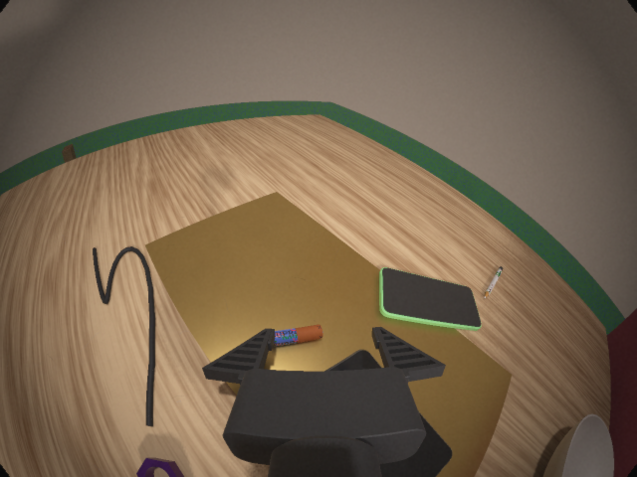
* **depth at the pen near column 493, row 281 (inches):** 12.8
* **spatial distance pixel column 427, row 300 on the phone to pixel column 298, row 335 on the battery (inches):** 6.6
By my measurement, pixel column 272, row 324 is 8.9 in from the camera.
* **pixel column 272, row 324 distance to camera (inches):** 8.9
